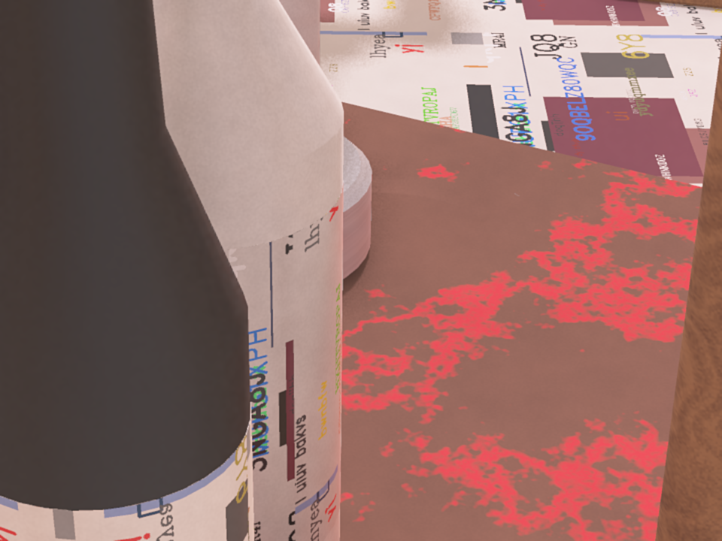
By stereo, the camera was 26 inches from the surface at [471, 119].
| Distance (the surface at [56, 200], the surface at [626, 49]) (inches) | 19.2 |
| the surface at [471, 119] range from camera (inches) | 26 |
